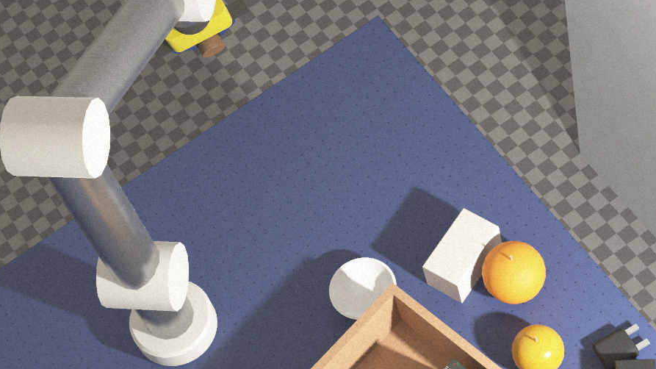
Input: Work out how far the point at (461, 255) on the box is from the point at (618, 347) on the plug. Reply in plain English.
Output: As the crow flies, the point at (461, 255) on the box to the point at (618, 347) on the plug is 0.21 m.
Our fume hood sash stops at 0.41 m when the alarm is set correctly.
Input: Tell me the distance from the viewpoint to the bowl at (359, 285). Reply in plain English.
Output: The camera is separated from the bowl at (359, 285) by 2.05 m.
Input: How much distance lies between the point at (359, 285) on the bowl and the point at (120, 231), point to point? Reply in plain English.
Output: A string stretched from the point at (359, 285) on the bowl to the point at (120, 231) would measure 0.37 m.
